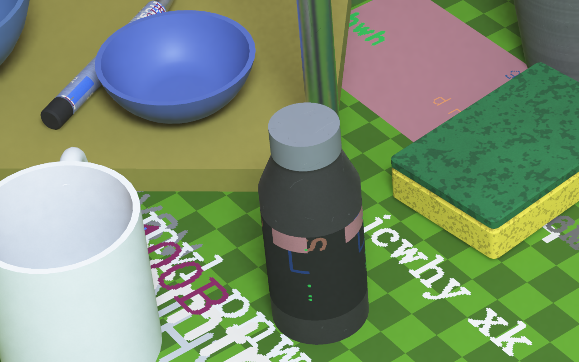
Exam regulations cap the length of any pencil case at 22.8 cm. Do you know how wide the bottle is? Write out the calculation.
Depth ≈ 78.5 cm
Edges: (261, 227), (362, 219)
Size in pixels = √((362 − 261)² + (227 − 219)²) = 101 px
Focal length ≈ 1830 px
Actual size = depth × size in pixels / focal length = 78.5 × 101 / 1830 = 4.3 cm
